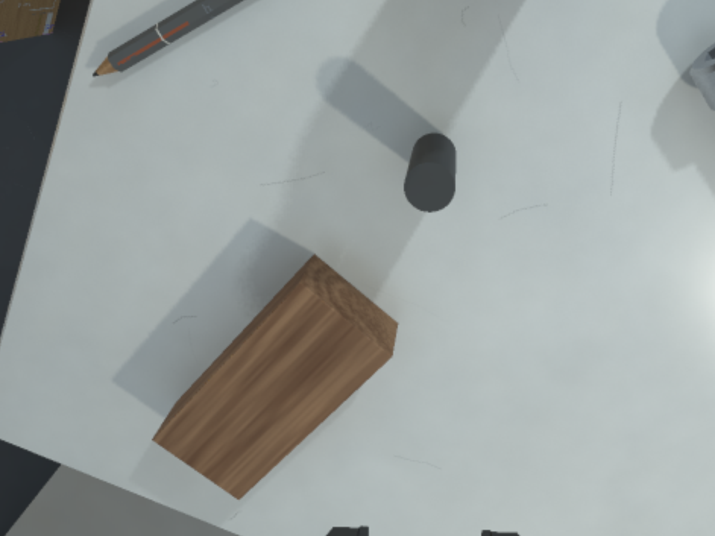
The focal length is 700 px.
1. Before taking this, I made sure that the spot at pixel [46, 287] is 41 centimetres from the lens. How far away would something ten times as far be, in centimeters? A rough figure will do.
410
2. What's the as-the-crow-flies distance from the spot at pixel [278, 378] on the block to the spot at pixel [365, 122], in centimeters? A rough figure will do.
14
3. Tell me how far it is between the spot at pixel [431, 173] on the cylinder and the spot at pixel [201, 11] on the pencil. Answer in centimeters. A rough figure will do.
13
